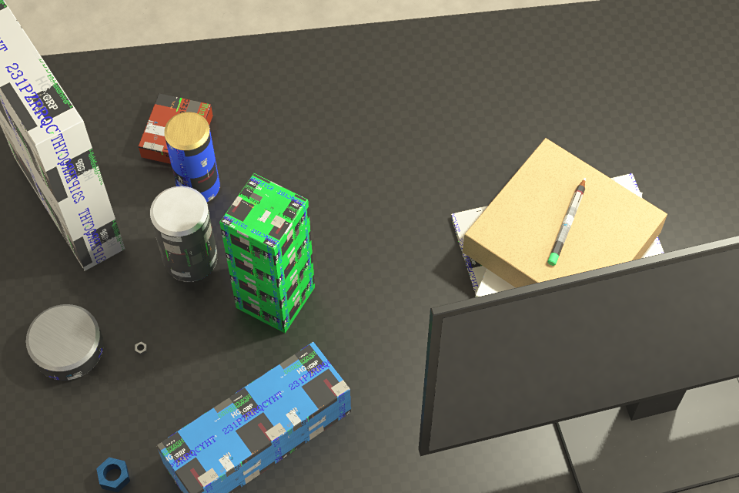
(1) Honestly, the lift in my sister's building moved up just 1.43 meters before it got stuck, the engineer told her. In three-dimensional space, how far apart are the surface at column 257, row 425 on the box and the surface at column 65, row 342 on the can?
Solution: The segment joining the surface at column 257, row 425 on the box and the surface at column 65, row 342 on the can has a length of 0.26 meters.
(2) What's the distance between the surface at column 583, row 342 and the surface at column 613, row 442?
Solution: Taking depth into account, the surface at column 583, row 342 and the surface at column 613, row 442 are 0.3 meters apart.
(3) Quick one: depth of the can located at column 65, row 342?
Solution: Seen from the camera, the can located at column 65, row 342 lies at a depth of 1.63 meters.
